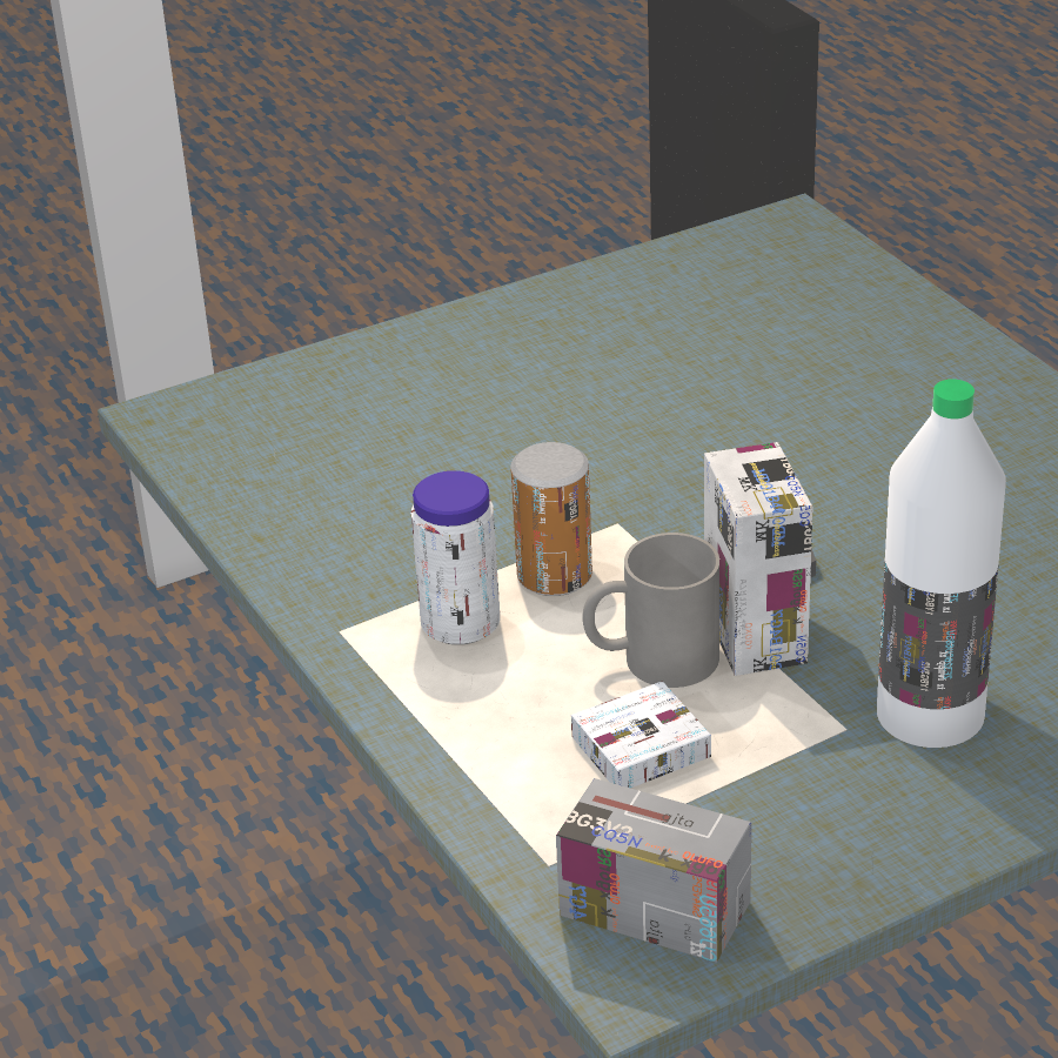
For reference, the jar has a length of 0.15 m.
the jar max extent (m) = 0.15
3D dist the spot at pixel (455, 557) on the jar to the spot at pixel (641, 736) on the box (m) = 0.23
